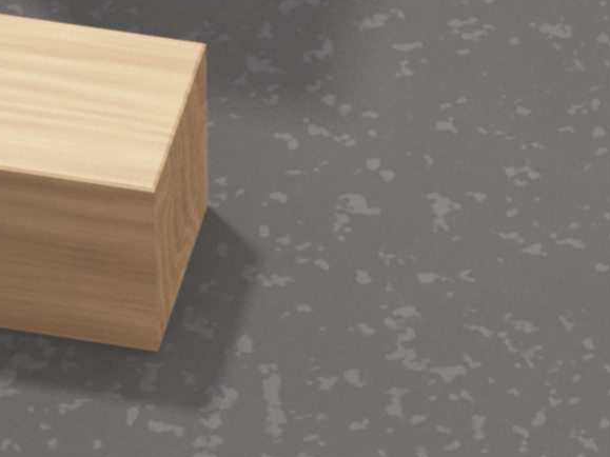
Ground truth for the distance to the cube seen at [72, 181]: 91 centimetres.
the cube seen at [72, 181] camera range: 91 centimetres.
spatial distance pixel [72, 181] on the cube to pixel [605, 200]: 13 centimetres.
